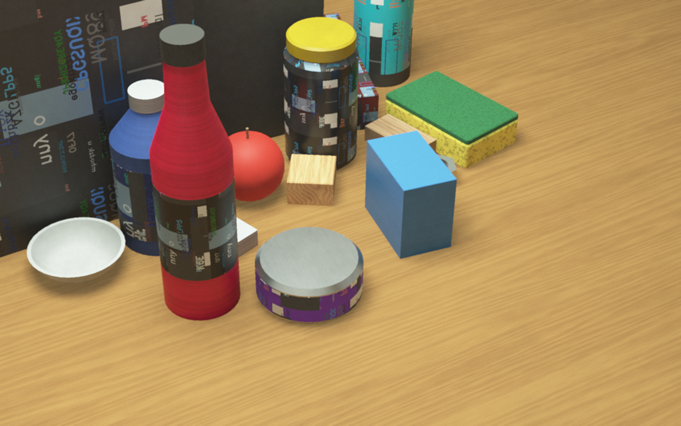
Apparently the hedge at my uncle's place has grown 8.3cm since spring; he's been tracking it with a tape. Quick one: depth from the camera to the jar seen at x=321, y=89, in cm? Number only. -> 98.2
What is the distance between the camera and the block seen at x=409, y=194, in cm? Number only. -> 90.5
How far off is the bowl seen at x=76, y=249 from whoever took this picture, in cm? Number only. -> 94.1
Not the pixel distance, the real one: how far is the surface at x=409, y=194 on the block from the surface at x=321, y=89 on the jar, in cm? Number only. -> 14
